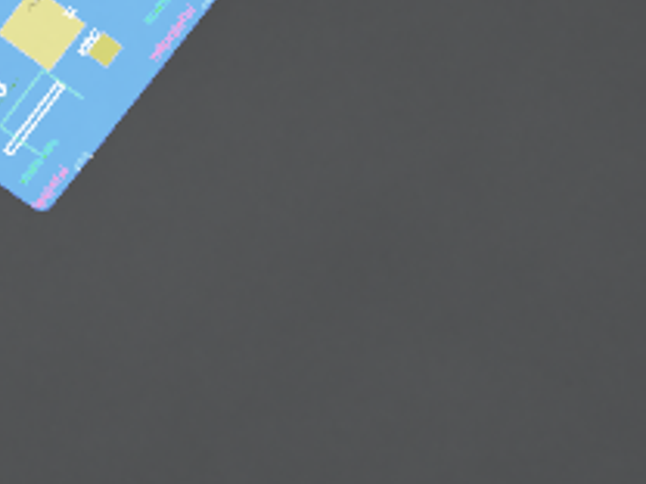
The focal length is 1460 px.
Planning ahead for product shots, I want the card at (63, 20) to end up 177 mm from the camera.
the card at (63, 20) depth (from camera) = 359 mm.
